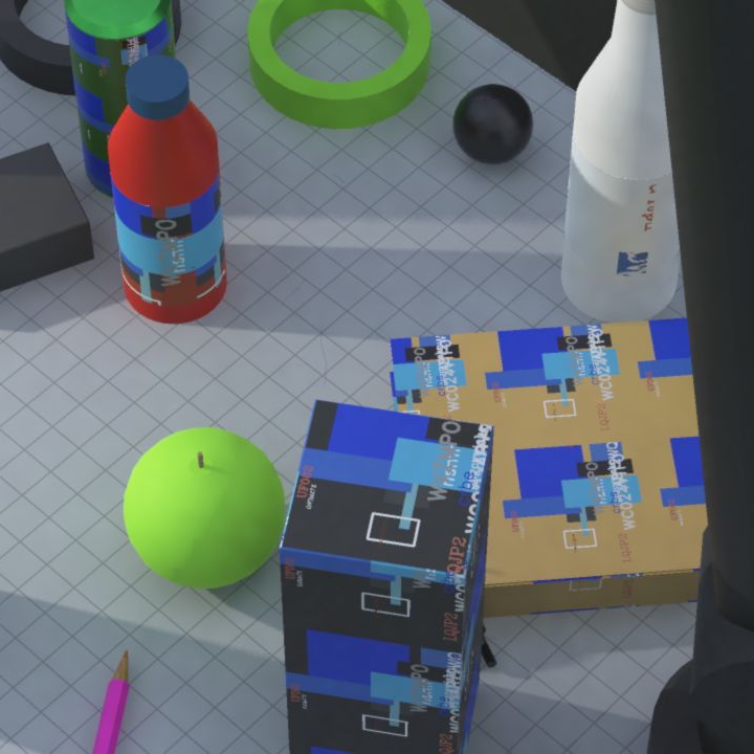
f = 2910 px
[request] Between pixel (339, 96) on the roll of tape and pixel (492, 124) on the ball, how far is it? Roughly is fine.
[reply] 0.1 meters.
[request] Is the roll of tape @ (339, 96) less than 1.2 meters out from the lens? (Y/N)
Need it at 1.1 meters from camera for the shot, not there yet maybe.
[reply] N.
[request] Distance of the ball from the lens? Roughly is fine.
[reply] 1.5 meters.
